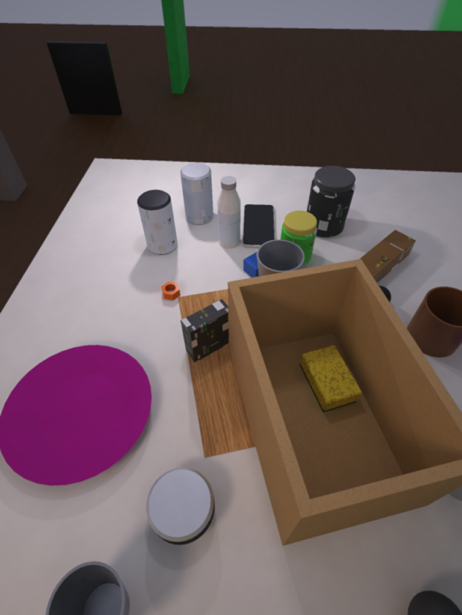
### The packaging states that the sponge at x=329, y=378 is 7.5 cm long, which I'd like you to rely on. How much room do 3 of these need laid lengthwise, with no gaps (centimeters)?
22.5 cm

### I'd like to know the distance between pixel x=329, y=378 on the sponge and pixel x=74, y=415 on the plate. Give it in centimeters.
31.6 cm

